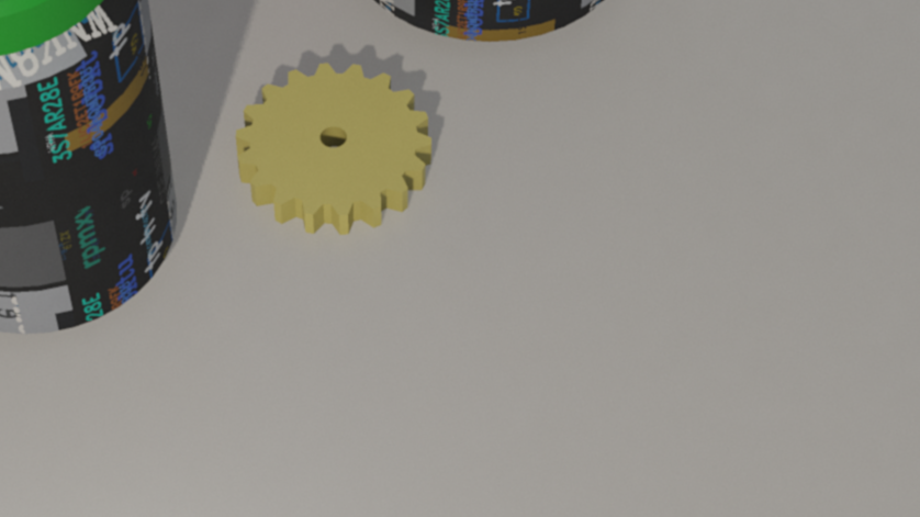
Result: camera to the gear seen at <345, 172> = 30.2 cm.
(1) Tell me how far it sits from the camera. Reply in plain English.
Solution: The range from the camera to the gear seen at <345, 172> is 30.2 cm.
